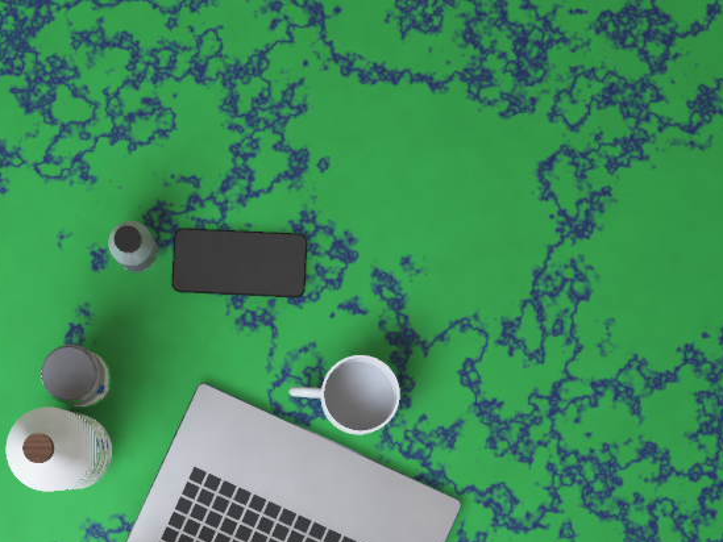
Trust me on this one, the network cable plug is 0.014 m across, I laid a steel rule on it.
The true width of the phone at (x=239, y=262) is 0.07 m.
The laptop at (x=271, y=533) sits 2.17 m from the camera.
